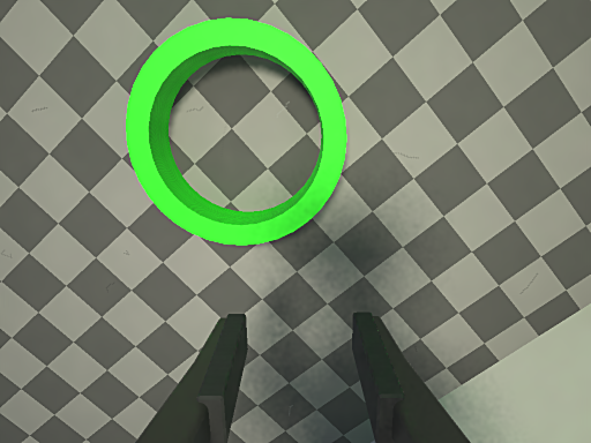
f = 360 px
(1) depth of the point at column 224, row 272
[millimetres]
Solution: The camera is 201mm from the point at column 224, row 272.
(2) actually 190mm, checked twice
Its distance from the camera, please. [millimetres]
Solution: The answer is 190mm.
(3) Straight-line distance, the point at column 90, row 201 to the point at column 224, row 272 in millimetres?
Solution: I get 75mm.
